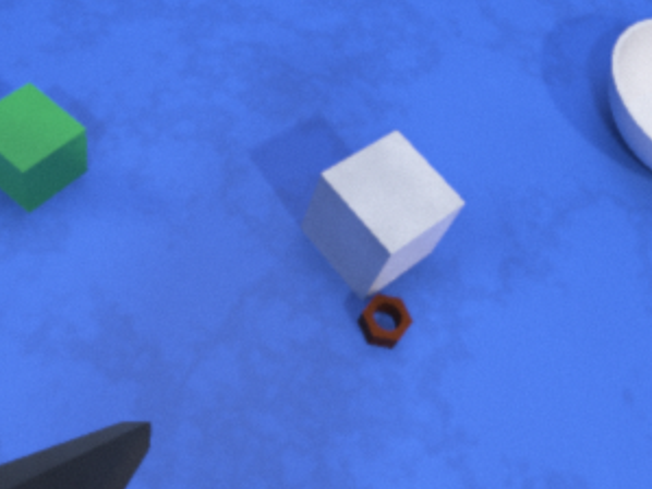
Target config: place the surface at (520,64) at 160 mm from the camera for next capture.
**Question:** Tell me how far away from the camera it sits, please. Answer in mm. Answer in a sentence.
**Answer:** The camera depth at the surface at (520,64) is 434 mm.

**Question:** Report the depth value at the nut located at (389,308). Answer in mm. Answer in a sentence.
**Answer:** The camera sees the nut located at (389,308) at a depth of 333 mm.

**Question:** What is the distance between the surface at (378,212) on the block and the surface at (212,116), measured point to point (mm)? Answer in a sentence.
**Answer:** The segment joining the surface at (378,212) on the block and the surface at (212,116) has a length of 106 mm.

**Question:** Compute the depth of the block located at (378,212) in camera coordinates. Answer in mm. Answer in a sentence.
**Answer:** Along the camera's viewing axis, the block located at (378,212) is 309 mm out.

